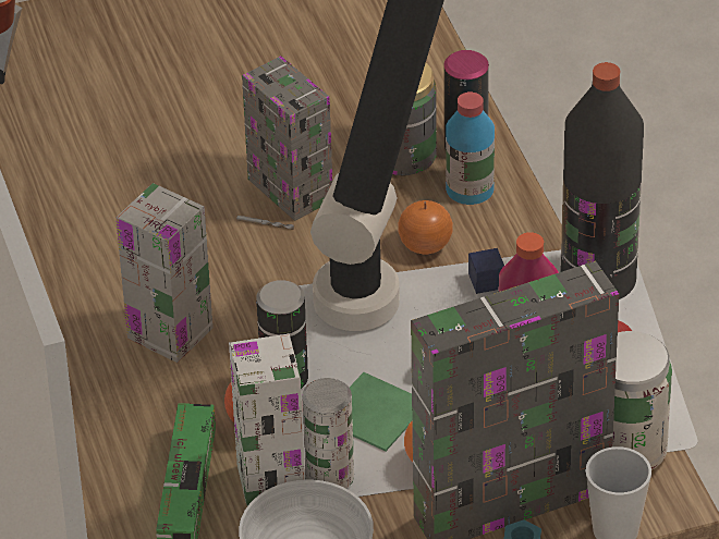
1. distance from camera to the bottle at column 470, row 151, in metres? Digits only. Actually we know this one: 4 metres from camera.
4
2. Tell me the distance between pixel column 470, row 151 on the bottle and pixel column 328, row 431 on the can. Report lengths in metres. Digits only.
0.5
